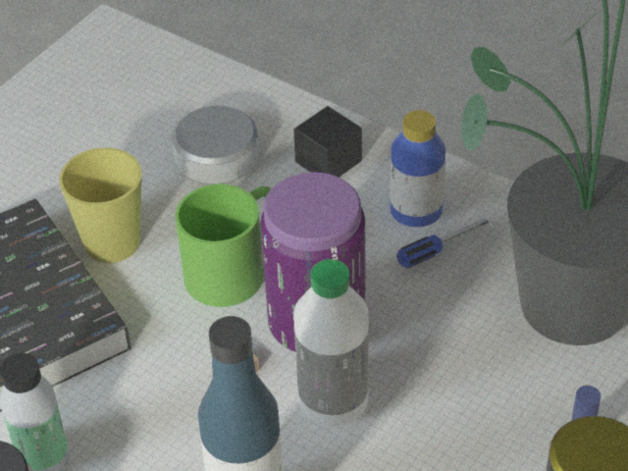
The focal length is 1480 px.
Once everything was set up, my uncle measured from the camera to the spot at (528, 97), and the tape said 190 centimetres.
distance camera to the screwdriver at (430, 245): 103.1 centimetres.
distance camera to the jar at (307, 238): 90.2 centimetres.
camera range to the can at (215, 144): 108.9 centimetres.
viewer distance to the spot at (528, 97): 190 centimetres.
